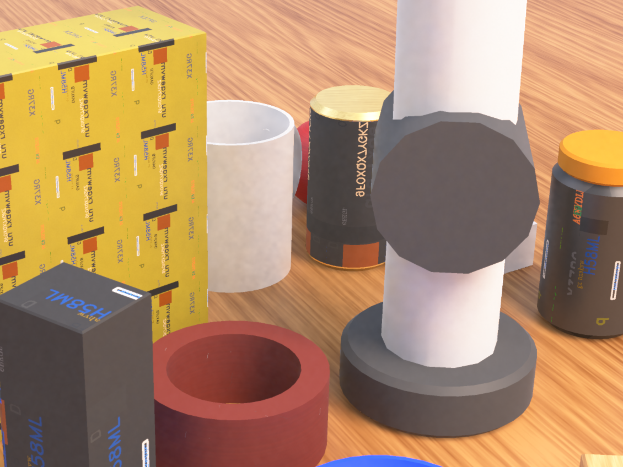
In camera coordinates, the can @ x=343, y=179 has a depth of 942 mm.
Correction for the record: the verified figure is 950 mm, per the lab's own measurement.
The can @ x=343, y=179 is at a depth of 950 mm.
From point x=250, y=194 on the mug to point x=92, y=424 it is 402 mm.
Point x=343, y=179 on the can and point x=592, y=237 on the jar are 183 mm apart.
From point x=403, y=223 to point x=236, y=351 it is 137 mm.
